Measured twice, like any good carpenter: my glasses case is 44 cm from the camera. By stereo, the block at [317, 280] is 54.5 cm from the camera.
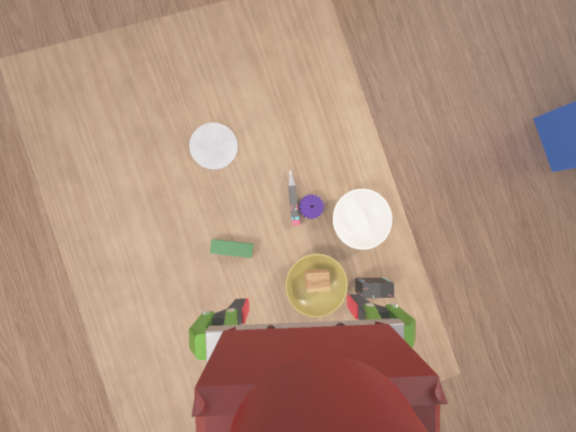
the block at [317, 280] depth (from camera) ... 54.5 cm
